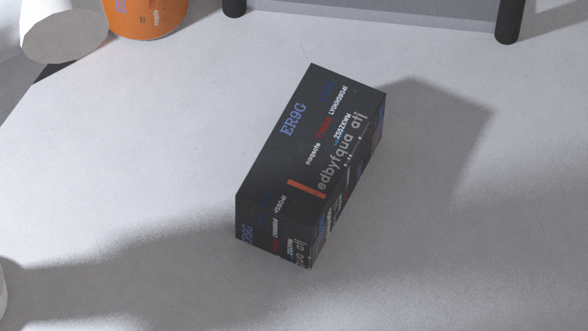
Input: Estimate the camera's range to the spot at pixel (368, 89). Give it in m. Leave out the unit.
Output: 1.6
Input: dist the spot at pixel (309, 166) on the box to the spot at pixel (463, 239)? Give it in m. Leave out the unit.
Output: 0.14
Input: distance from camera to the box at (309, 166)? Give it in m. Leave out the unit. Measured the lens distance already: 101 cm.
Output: 1.01
